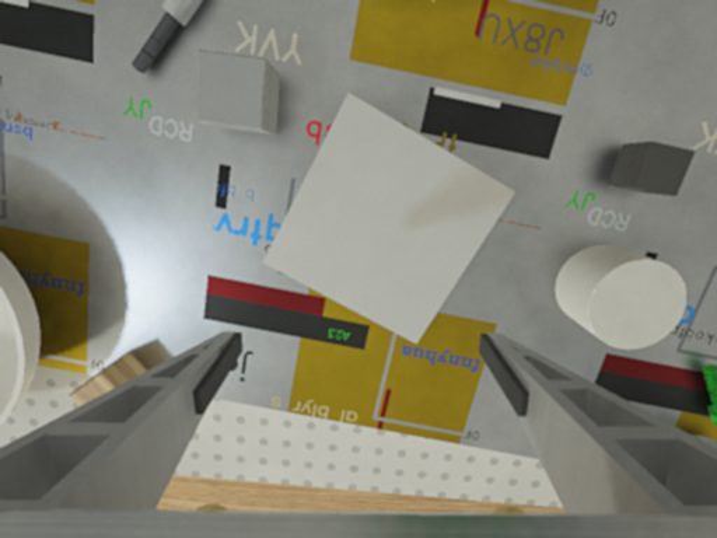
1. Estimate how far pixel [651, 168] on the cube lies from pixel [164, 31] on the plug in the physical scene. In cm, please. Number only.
23
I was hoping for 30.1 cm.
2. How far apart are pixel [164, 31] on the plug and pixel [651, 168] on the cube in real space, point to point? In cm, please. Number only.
23
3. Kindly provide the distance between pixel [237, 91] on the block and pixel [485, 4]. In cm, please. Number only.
12
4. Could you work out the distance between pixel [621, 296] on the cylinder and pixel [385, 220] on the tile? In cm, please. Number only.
11.5
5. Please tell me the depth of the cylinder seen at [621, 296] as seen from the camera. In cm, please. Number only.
17.8
